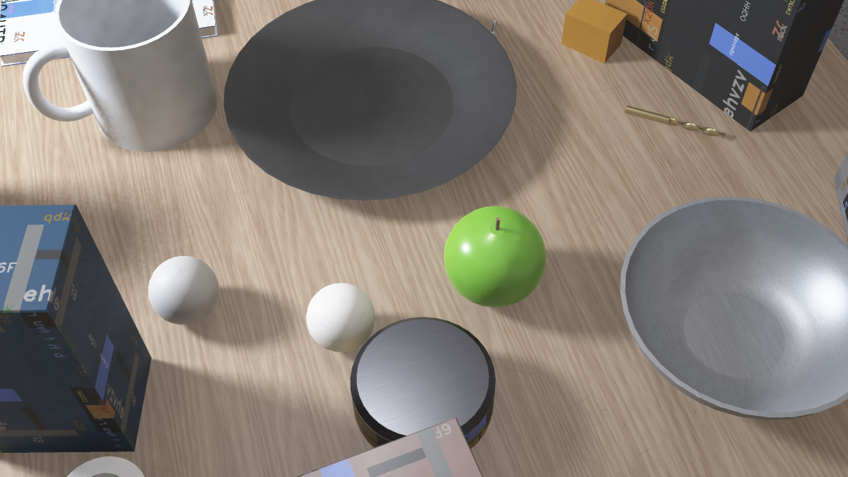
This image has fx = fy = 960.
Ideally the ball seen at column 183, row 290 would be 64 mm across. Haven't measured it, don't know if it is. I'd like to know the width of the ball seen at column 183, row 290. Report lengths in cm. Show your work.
Depth ≈ 60.0 cm
Edge pixels: (148, 290), (218, 290)
Apparent size = 218 - 148 = 70 px
Real size = depth * apparent size / focal length = 60.0 * 70 / 960 = 4.4 cm
